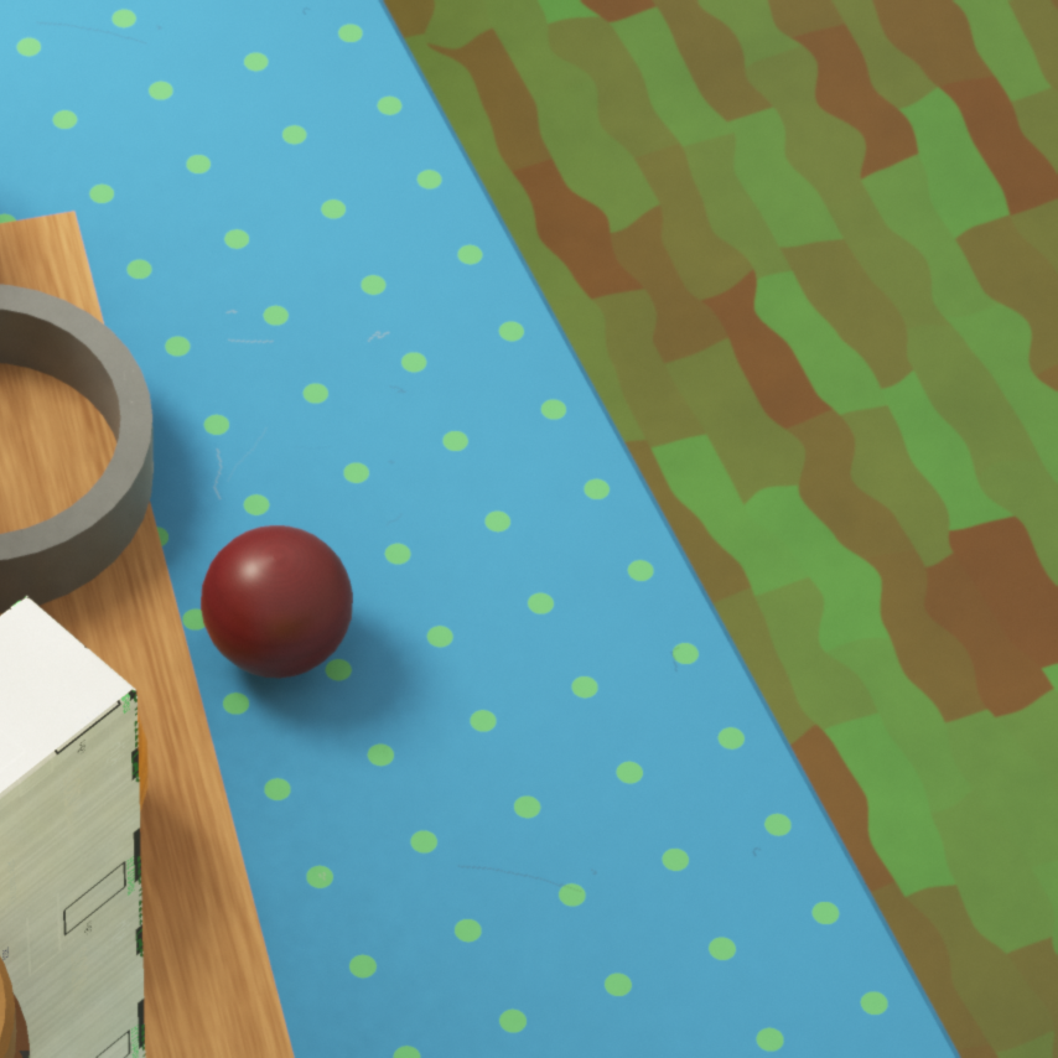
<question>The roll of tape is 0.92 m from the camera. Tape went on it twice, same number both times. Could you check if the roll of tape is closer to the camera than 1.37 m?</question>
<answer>yes</answer>
